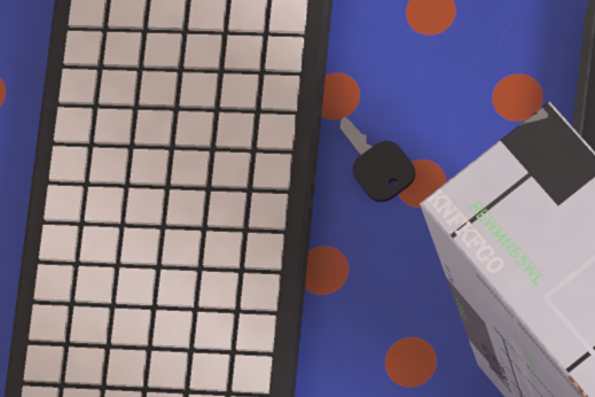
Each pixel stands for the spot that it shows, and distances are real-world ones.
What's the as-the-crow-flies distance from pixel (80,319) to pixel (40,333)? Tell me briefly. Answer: Looks like 0.02 m.
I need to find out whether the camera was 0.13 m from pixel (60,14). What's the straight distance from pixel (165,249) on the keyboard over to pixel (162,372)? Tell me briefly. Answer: The distance is about 0.06 m.
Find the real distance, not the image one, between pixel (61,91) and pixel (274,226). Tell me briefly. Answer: My estimate is 0.12 m.
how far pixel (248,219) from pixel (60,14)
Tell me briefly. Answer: Approximately 0.14 m.
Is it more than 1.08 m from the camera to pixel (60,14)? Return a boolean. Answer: true
